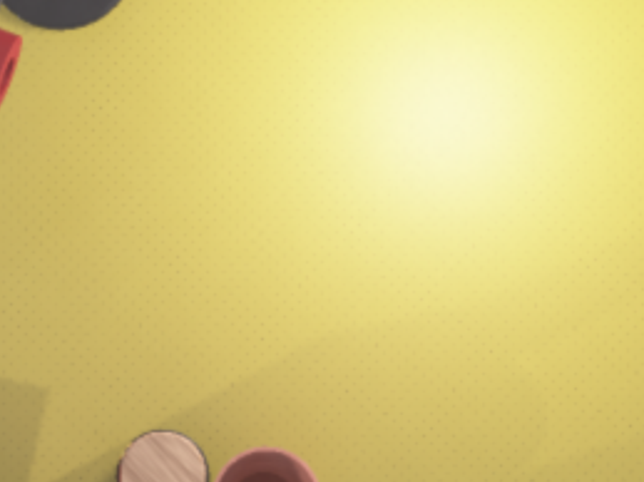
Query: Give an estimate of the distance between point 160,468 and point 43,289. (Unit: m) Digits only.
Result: 0.2
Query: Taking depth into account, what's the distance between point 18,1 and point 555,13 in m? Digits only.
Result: 0.43
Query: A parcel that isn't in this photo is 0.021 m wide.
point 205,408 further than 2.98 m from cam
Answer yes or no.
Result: no
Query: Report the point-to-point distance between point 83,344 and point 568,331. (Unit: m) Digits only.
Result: 0.39
